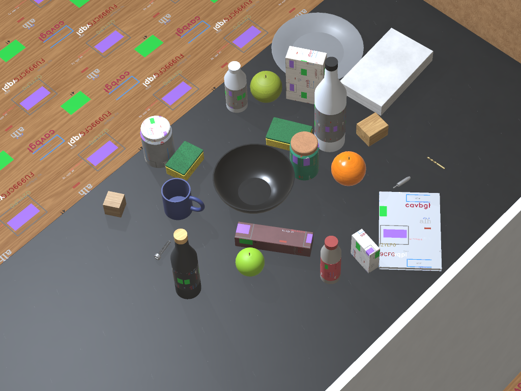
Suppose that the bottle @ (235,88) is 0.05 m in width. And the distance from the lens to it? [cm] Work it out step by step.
Physical span = 5.0 cm (given)
Edge pixels: (225, 87), (246, 86)
Apparent span = √((246 - 225)² + (87 - 86)²) = 21 px
Focal length ≈ 1300 px
Depth = focal length × physical span / apparent span = 1300 × 5.0 / 21 = 309.5 cm
